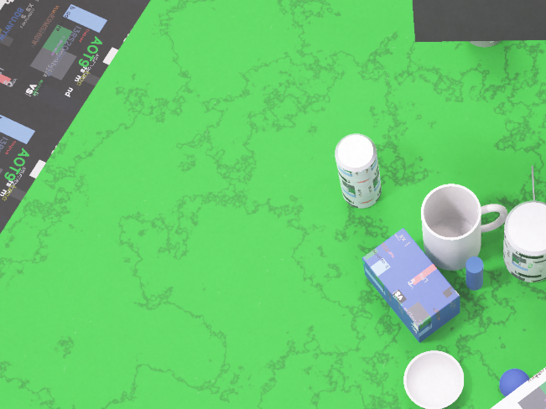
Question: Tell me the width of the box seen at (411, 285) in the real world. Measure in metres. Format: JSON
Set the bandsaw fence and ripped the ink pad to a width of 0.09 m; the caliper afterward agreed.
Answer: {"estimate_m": 0.08}

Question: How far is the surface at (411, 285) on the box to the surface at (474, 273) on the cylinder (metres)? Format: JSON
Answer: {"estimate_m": 0.08}

